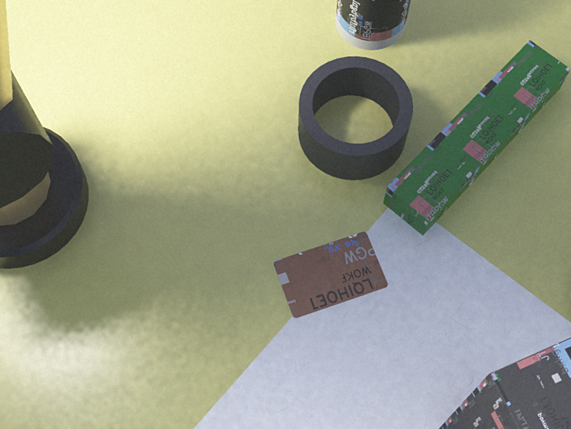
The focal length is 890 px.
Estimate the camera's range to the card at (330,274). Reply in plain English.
Estimated at 759 millimetres.
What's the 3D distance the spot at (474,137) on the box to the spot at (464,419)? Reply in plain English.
Roughly 260 millimetres.
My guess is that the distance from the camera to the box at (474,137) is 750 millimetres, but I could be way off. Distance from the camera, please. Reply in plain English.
The box at (474,137) sits about 772 millimetres away.
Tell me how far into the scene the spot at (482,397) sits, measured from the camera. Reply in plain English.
About 563 millimetres.
